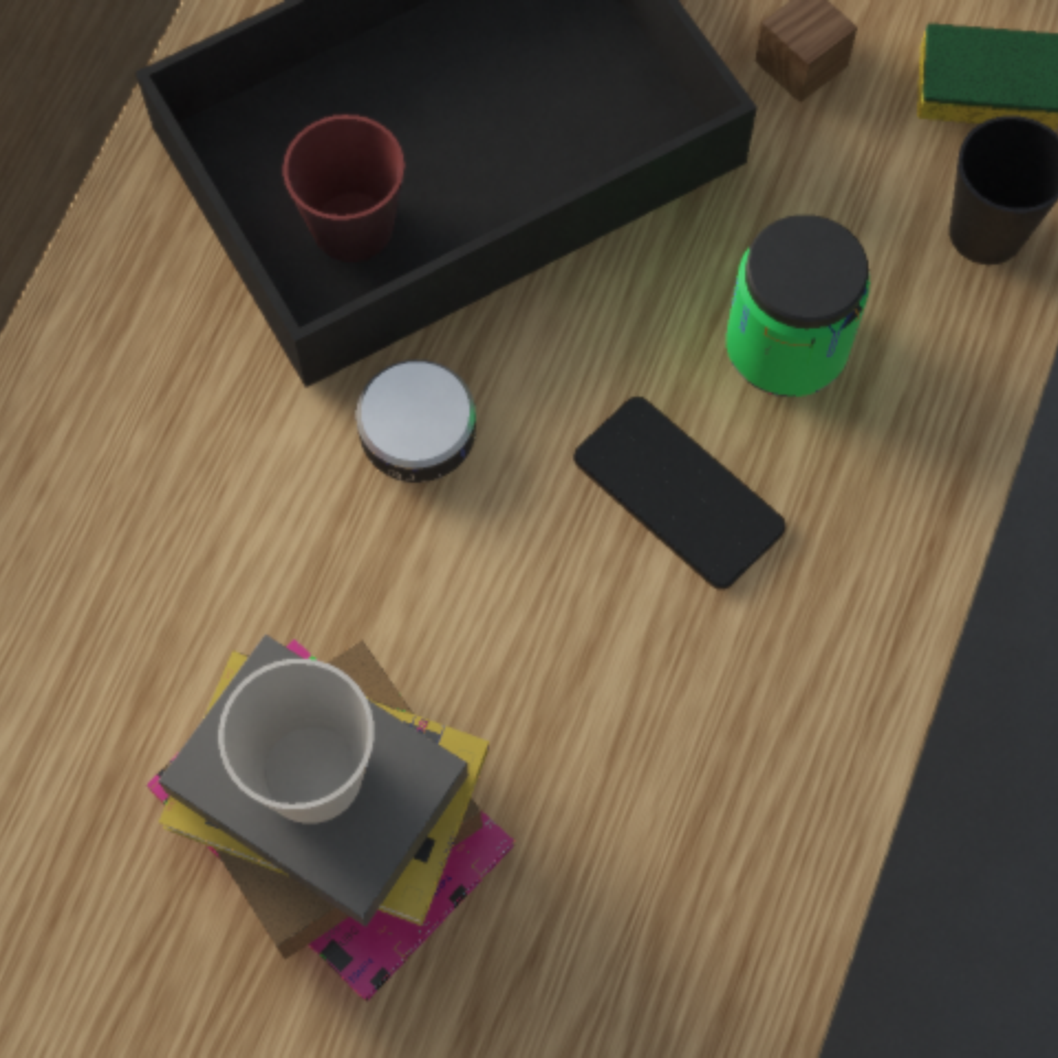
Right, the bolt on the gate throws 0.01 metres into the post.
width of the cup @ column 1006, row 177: 0.1 metres
